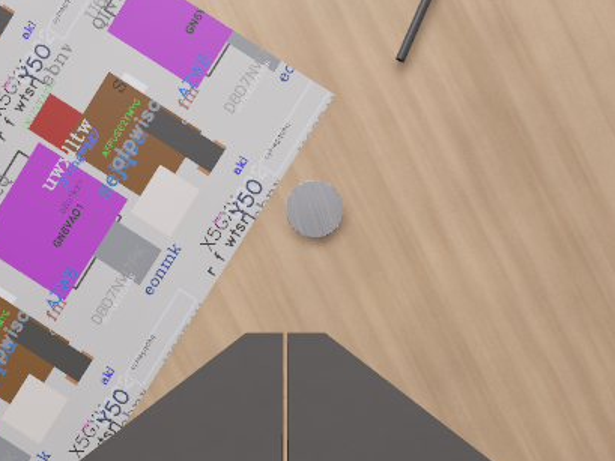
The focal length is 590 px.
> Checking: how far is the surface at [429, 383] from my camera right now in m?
0.199 meters
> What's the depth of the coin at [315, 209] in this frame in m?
0.197 meters
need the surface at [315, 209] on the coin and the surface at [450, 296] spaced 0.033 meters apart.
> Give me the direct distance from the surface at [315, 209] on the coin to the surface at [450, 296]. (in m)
0.054 meters
